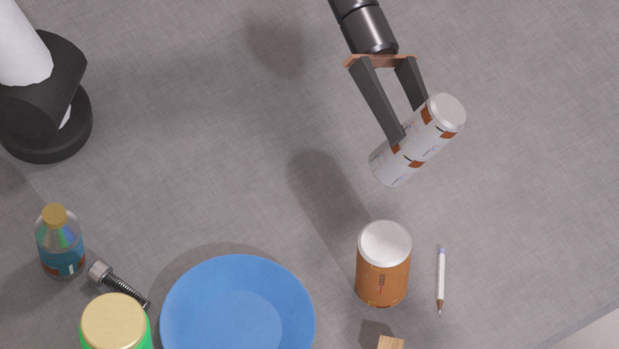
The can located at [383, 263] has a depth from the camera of 2.6 meters.
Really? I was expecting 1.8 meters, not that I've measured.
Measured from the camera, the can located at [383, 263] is 2.6 meters away.
